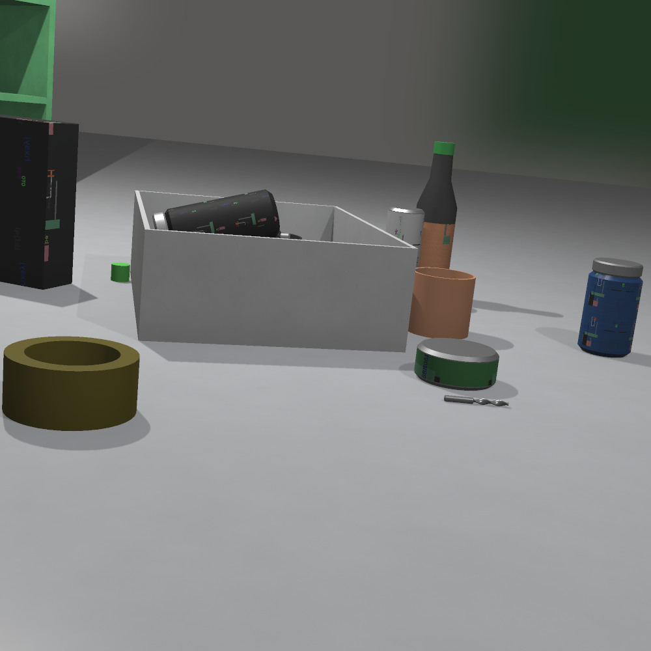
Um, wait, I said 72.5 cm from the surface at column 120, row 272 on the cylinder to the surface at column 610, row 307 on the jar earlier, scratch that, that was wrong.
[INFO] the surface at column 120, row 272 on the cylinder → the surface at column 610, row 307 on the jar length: 65.1 cm.
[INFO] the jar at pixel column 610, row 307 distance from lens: 115.7 cm.
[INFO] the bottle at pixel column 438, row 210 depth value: 139.4 cm.
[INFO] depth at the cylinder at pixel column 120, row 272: 132.3 cm.
